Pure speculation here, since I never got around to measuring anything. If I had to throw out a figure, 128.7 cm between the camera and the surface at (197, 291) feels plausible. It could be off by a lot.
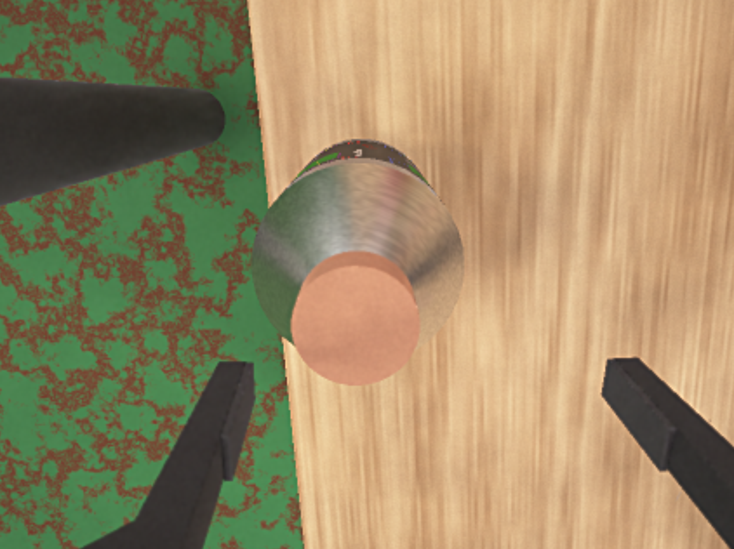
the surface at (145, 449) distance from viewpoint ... 105.3 cm
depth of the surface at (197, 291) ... 95.8 cm
